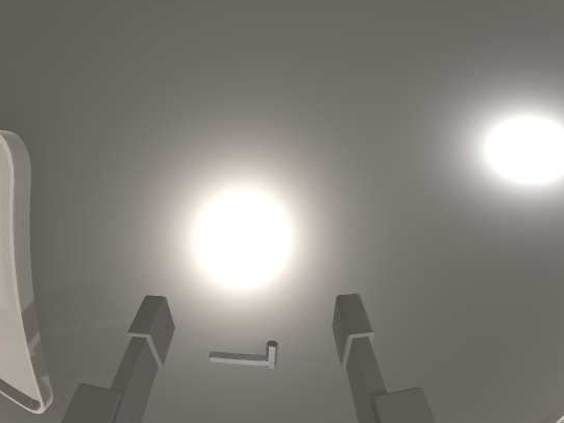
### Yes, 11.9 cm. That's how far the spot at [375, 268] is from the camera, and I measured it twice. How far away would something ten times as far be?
That would be 119 cm.

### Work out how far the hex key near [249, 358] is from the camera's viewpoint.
The depth is 12.1 cm.

